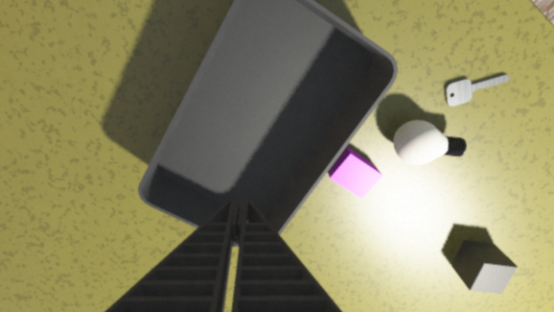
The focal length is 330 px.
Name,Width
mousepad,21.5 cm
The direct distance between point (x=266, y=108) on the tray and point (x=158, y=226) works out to 16.1 cm.
